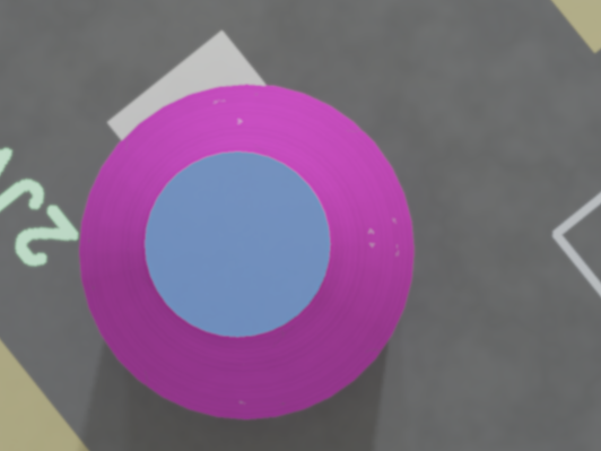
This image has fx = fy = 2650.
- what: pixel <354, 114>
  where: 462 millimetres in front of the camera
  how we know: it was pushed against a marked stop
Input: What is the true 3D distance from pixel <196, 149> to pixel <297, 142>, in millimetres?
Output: Around 14 millimetres.
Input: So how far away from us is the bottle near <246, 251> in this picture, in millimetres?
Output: Around 338 millimetres.
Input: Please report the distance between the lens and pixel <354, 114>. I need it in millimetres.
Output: 462 millimetres.
